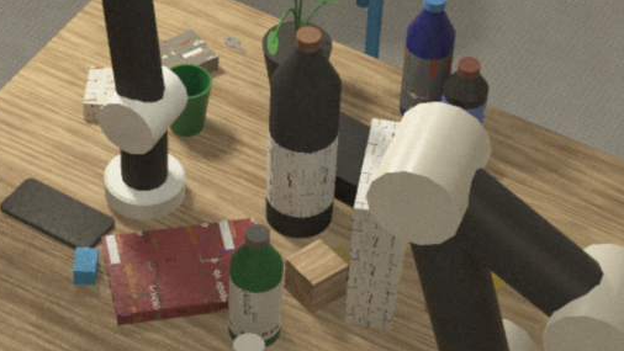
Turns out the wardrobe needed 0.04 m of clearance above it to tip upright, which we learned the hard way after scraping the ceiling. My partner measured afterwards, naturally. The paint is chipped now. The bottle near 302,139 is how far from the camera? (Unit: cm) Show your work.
True size ≈ 8.4 cm
Opposite edges: (269, 130), (337, 133)
Size in the image = sqrt((337 - 269)^2 + (133 - 130)^2) = 68 px
Focal length ≈ 2120 px
Depth = focal length * true size / size in the image = 2120 * 8.4 / 68 = 261.9 cm
